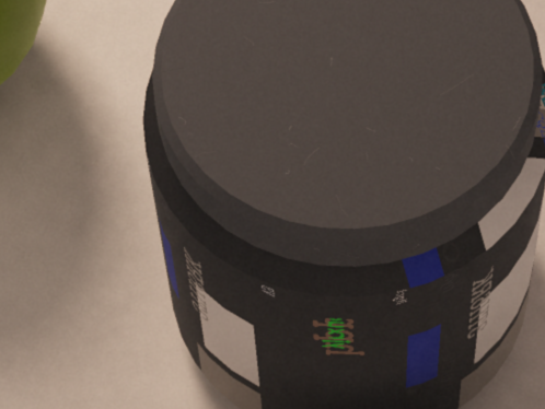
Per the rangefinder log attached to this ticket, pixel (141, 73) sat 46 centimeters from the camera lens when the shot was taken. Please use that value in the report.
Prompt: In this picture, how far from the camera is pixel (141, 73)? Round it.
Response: 46 centimeters.

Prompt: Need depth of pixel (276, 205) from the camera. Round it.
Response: 35 centimeters.

